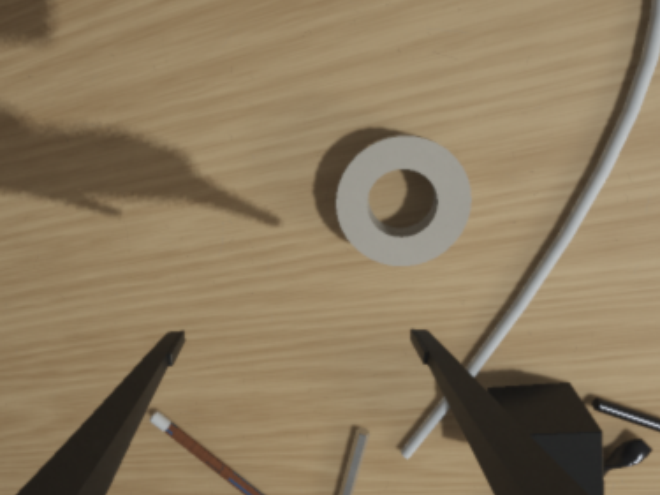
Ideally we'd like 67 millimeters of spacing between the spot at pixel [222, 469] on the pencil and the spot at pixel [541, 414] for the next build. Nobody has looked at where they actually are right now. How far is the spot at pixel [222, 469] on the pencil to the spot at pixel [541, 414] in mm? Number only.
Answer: 192
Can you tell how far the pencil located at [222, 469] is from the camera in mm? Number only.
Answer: 290
